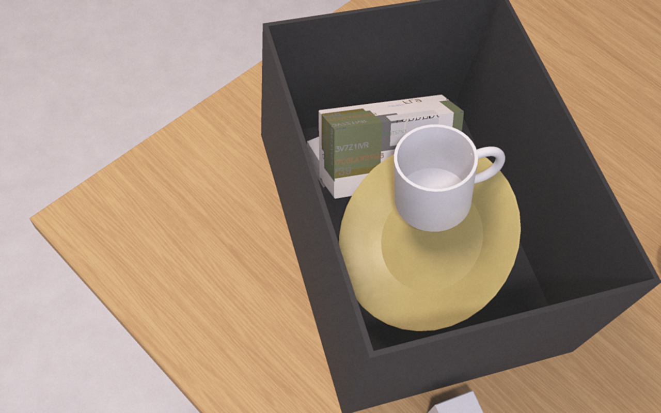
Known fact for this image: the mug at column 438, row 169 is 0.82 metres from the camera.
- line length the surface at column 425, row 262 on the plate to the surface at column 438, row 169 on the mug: 0.11 metres
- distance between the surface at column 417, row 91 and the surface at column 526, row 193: 0.22 metres
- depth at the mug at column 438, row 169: 0.82 metres
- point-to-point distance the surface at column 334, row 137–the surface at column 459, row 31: 0.23 metres
